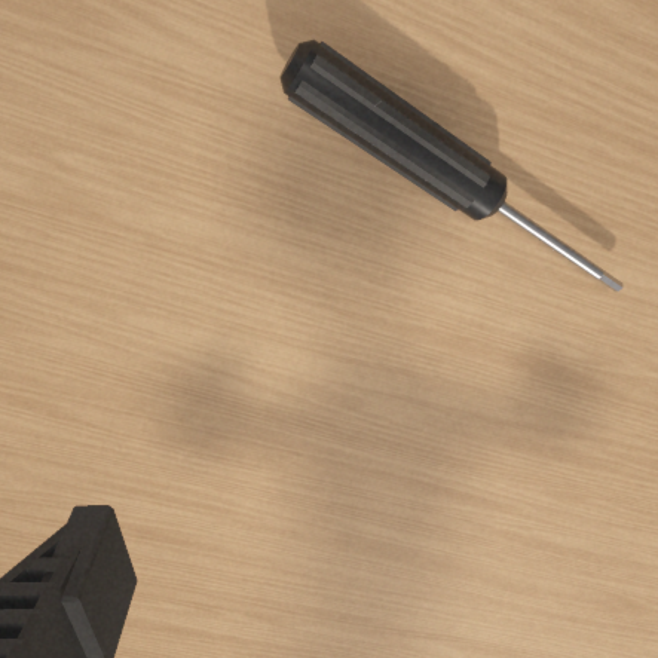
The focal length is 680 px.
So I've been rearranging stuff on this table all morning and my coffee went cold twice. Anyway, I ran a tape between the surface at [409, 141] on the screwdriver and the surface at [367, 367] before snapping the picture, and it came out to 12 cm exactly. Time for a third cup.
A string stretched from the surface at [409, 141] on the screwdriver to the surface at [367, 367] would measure 12 cm.
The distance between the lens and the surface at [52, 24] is 24.9 cm.
